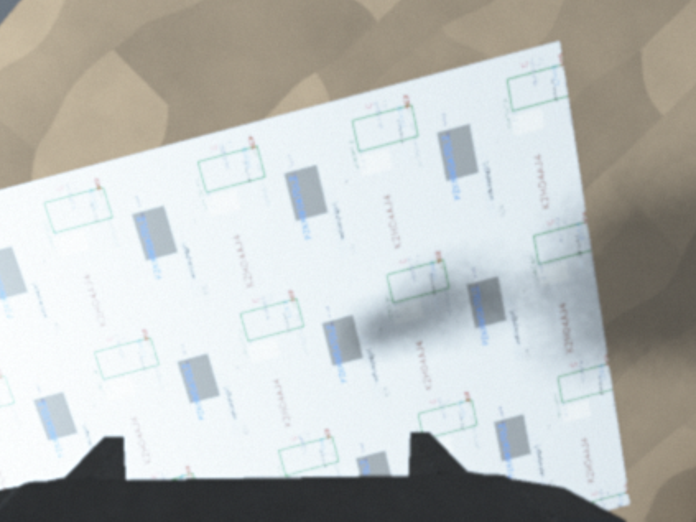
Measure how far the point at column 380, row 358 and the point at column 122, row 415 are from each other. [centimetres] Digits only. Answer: 11.6
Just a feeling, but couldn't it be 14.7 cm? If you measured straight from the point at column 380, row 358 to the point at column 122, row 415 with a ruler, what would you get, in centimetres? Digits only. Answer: 11.6
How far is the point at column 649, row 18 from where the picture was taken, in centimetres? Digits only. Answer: 22.9
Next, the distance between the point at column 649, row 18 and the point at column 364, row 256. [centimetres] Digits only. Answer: 14.7
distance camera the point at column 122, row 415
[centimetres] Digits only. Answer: 20.1
